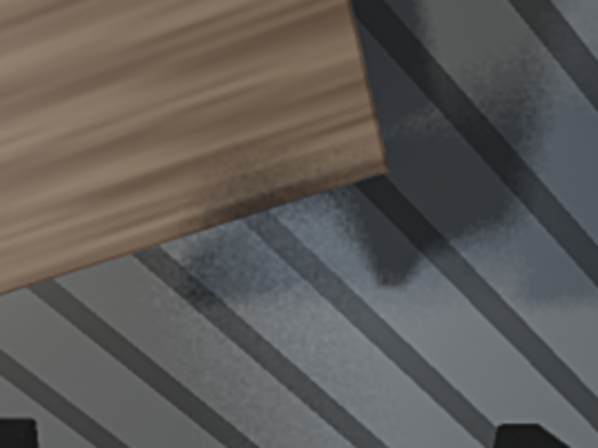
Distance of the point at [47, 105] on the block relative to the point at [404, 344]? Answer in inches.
4.2
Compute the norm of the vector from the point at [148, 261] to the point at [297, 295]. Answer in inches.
1.4
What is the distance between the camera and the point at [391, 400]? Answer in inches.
6.8
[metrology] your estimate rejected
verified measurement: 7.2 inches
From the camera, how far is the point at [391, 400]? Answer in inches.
7.2
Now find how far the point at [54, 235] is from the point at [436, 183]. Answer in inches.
3.7
